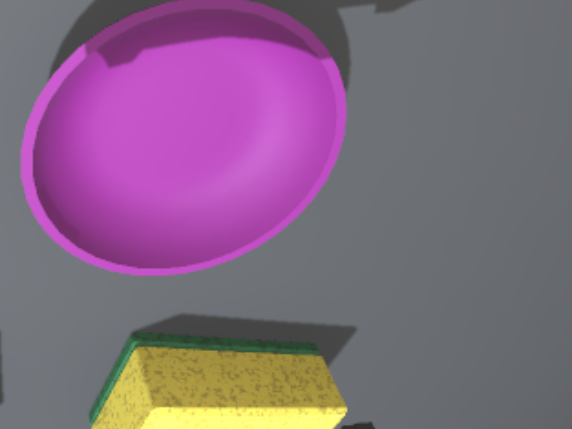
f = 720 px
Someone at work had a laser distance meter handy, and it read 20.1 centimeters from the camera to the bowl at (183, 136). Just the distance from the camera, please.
20.1 centimeters

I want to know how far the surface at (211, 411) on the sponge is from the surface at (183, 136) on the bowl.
Roughly 10 centimeters

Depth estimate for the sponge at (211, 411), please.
Roughly 24.2 centimeters

